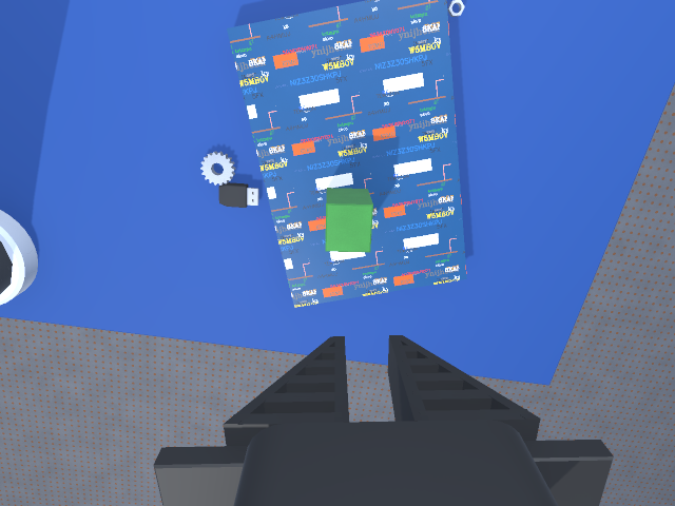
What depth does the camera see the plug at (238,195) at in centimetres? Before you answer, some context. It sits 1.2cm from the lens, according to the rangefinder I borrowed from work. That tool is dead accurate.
It looks closer to 34cm, so I'd double-check that 1.2cm.
